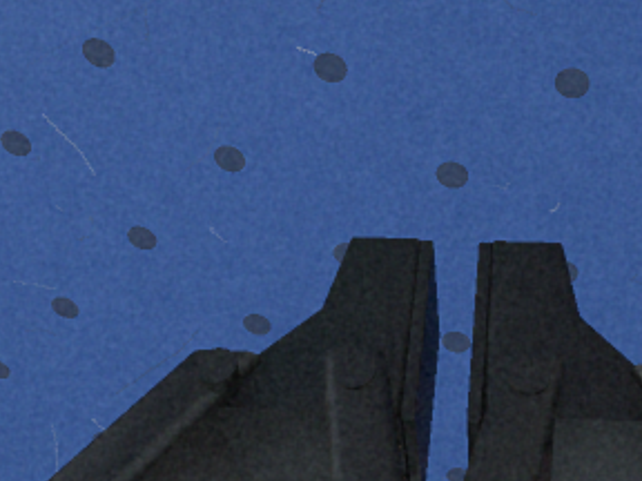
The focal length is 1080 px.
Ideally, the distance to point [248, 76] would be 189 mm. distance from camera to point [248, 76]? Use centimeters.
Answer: 25.8 cm
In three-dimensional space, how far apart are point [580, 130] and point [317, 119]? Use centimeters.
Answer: 6.3 cm
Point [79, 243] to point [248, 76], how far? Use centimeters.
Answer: 7.8 cm
